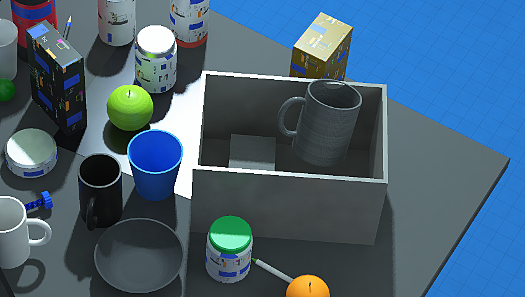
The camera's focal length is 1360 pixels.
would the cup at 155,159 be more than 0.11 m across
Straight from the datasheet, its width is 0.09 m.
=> No
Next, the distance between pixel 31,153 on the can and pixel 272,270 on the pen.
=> About 0.45 m
